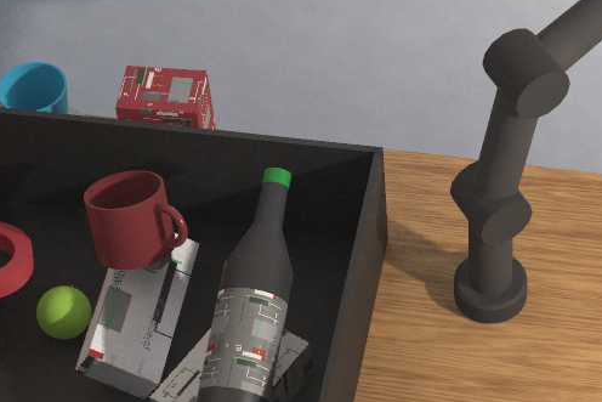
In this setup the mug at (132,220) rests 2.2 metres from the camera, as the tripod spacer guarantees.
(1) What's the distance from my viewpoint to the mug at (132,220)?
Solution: 2.2 metres.
